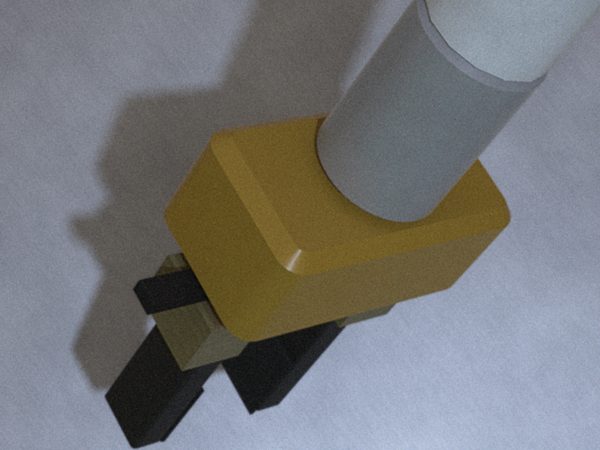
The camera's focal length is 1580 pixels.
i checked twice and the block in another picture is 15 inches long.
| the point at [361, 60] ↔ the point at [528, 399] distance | 7 inches |
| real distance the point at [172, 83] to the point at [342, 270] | 10 inches |
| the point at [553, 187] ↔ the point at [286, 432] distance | 6 inches |
